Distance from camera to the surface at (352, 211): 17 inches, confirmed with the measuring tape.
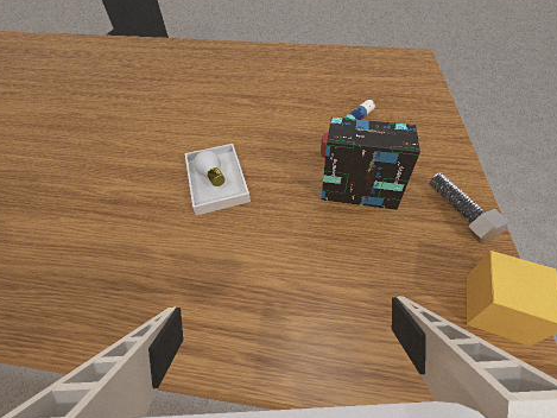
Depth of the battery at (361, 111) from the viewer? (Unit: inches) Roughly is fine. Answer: 22
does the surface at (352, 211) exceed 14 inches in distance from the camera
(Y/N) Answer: Y
